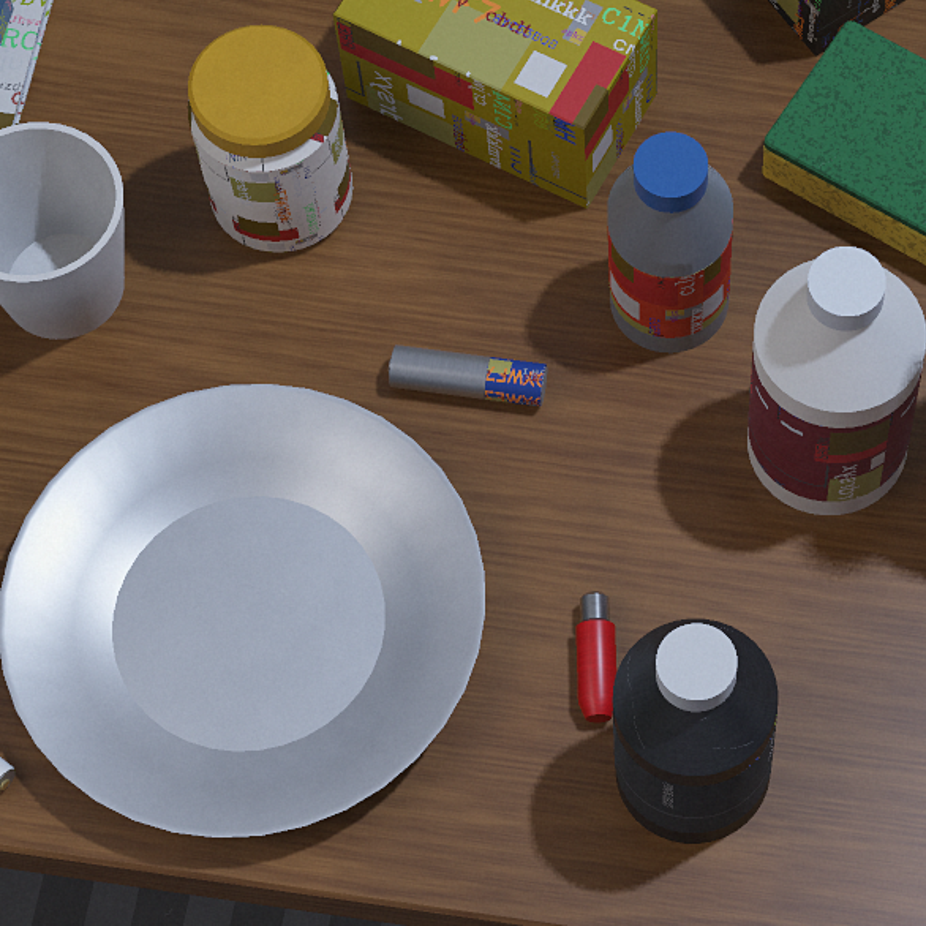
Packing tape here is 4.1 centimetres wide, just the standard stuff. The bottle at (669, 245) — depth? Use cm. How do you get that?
Real size: about 5.0 cm
Edge pixels: (609, 241), (730, 241)
Size in the image = 730 - 609 = 121 px
Focal length: about 3150 px
Distance from the camera = focal length * real size / size in the image = 3150 * 5.0 / 121 = 130.2 cm
